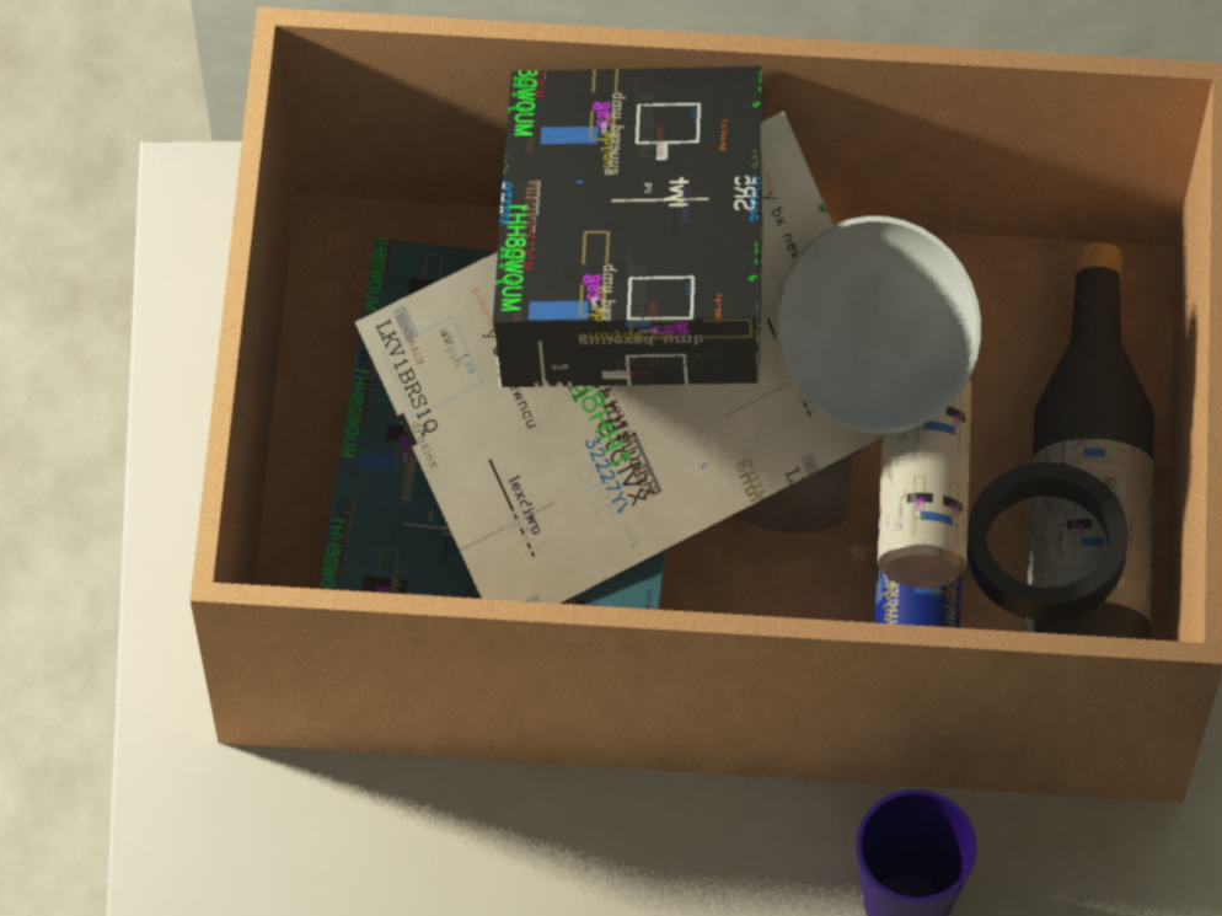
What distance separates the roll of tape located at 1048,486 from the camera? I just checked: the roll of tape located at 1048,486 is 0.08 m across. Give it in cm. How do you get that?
True span = 8.0 cm (as stated)
Opposite edges: (968, 541), (1126, 541)
Span in pixels = 1126 − 968 = 158 px
Focal length ≈ 4760 px
Distance from the camera = focal length × true span / span in pixels = 4760 × 8.0 / 158 = 241.0 cm
